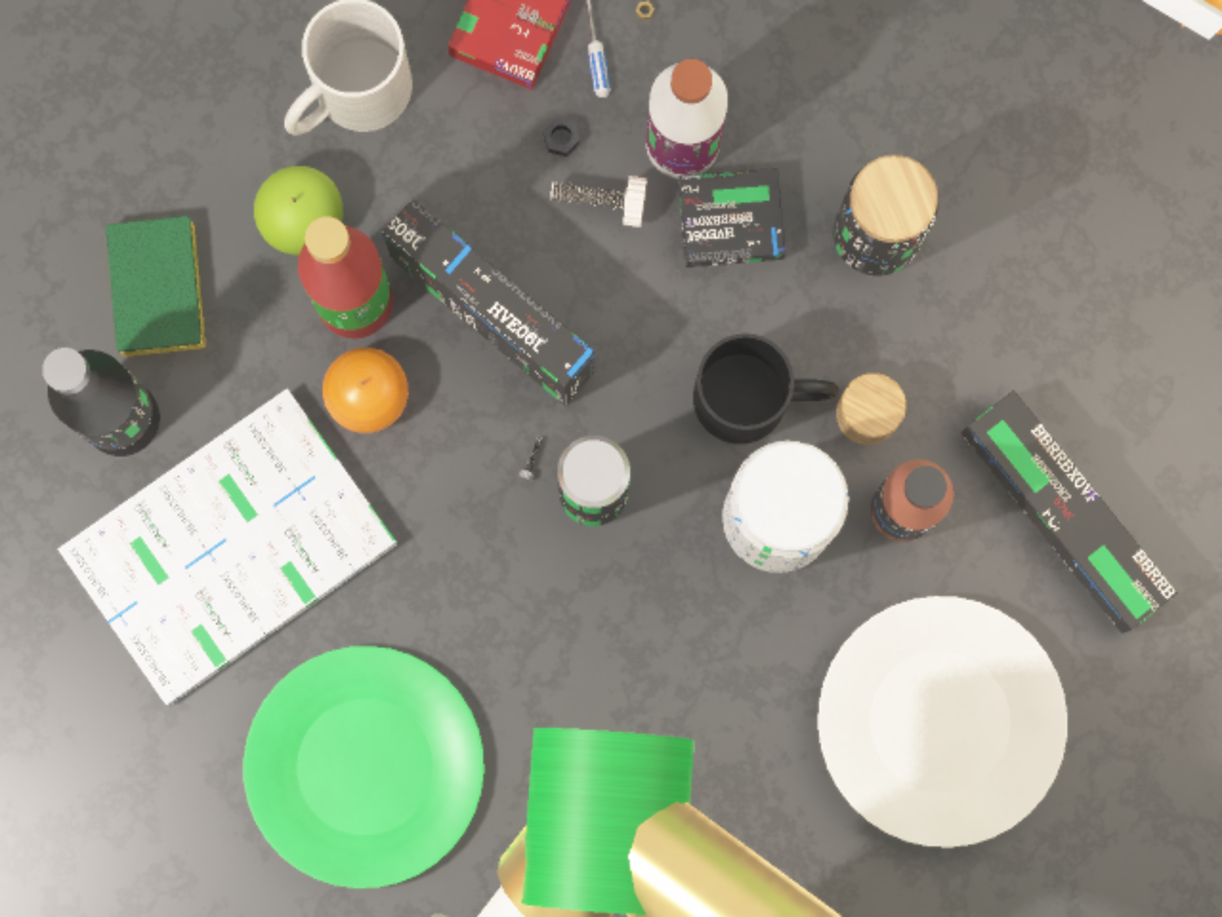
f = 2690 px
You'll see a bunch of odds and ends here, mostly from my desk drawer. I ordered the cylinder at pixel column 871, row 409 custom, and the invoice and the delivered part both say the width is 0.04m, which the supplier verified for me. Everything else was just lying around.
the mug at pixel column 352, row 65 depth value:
1.72m
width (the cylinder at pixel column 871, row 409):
0.04m
